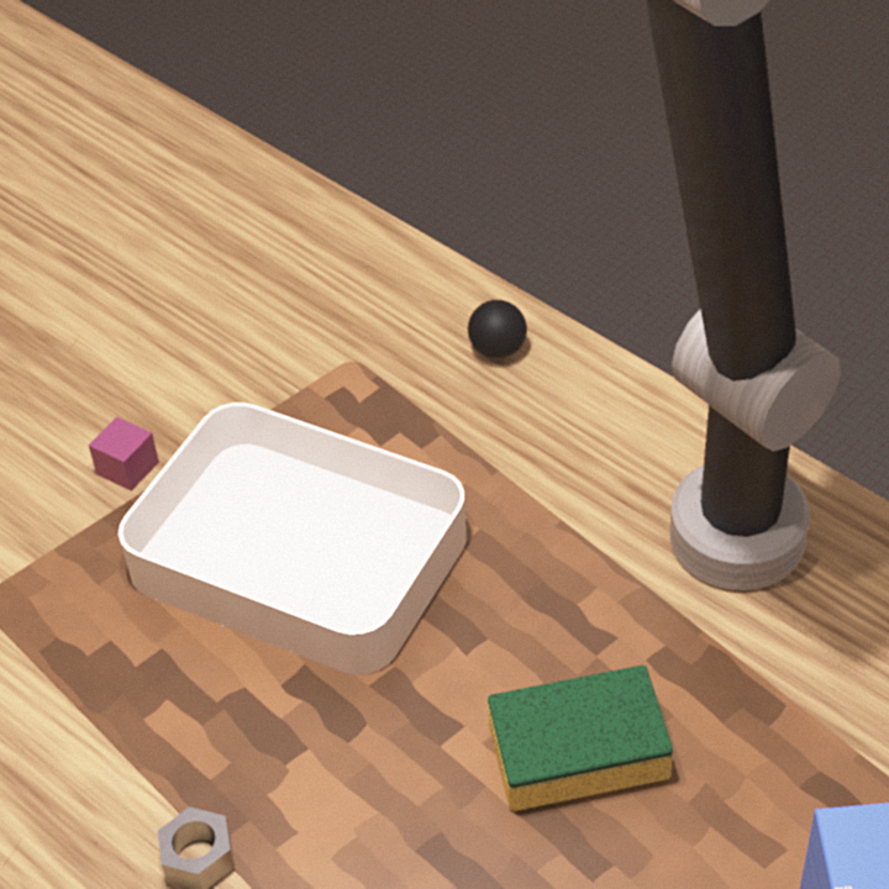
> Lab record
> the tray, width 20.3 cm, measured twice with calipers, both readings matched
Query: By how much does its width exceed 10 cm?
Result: That would be 10.3 cm.
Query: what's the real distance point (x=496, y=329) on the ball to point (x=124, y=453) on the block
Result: 27.2 cm
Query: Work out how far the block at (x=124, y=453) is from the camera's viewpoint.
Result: 124.5 cm from the camera.
